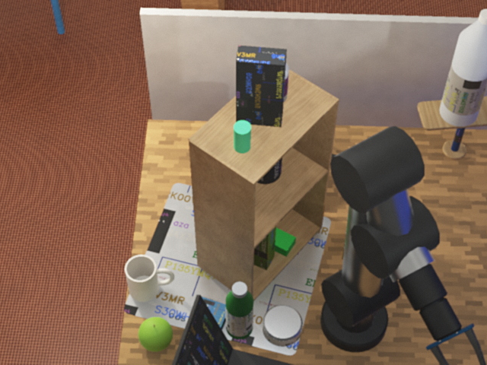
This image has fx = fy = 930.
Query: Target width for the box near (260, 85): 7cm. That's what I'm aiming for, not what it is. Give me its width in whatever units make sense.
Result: 9cm
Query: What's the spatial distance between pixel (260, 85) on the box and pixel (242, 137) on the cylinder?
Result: 10cm
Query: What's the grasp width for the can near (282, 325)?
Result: 8cm
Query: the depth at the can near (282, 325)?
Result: 196cm
